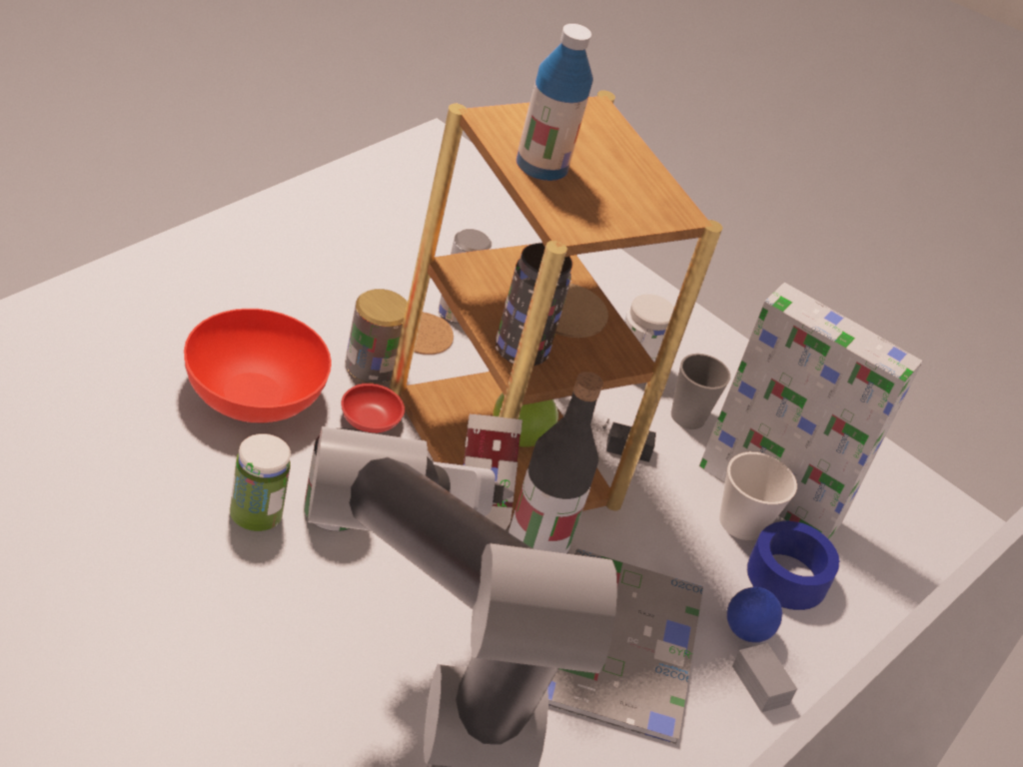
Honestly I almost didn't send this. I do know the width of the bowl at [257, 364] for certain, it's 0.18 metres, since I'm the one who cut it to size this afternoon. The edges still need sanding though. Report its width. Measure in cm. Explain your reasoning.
Real size = 18.0 cm (given)
Answer: 18.0 cm
